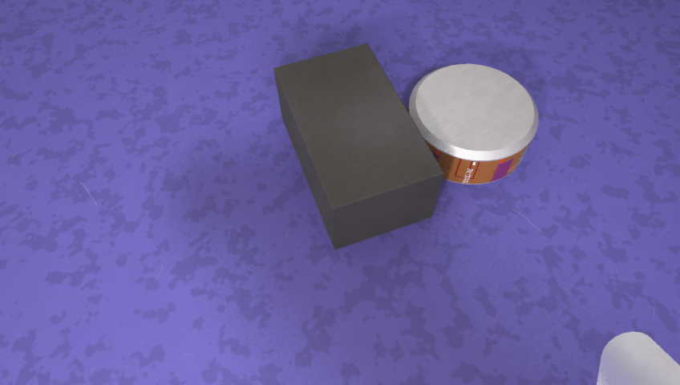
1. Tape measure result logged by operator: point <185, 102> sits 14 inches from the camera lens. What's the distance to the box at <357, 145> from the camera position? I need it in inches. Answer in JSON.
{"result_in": 10.6}
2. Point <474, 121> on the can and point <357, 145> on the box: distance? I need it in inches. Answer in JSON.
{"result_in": 3.2}
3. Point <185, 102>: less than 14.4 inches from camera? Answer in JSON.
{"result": true}
